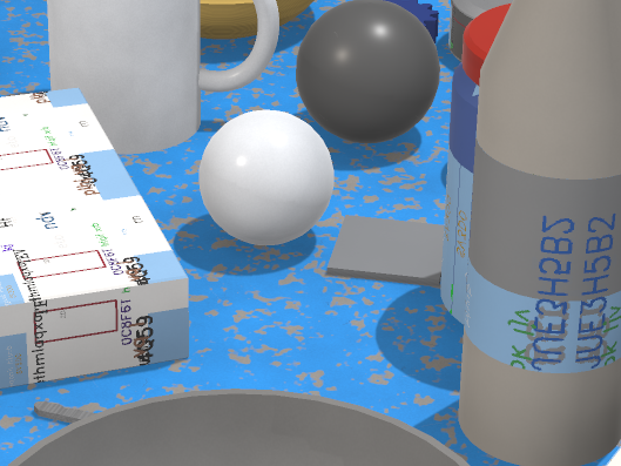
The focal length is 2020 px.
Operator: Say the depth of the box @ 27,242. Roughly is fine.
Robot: Roughly 78cm.
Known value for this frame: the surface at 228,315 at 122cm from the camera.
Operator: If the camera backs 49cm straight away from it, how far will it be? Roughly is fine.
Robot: 171cm.
